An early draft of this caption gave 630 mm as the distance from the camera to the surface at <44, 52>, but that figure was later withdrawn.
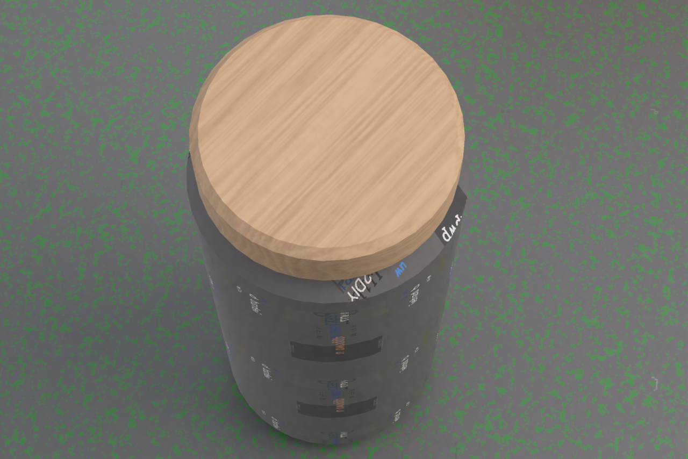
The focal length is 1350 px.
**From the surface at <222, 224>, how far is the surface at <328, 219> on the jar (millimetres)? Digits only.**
23

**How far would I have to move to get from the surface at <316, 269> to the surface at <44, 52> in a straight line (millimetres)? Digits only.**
216

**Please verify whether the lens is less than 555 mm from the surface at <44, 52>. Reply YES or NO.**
YES

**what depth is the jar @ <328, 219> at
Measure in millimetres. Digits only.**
270

